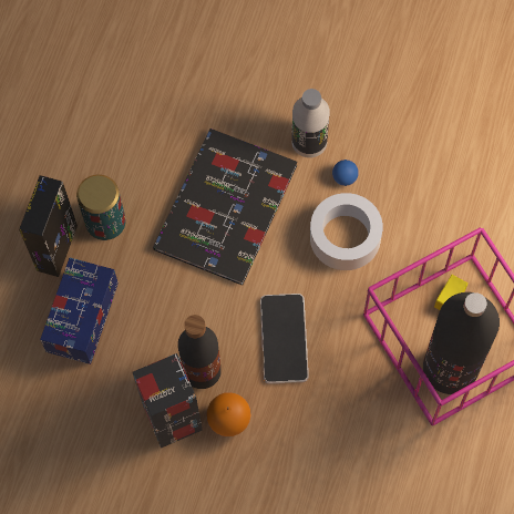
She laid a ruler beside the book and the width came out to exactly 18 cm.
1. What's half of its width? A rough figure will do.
9 cm
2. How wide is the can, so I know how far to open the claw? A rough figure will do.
around 7 cm
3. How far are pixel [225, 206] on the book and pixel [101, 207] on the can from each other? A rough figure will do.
around 25 cm
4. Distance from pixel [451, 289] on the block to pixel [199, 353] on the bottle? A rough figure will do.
around 49 cm
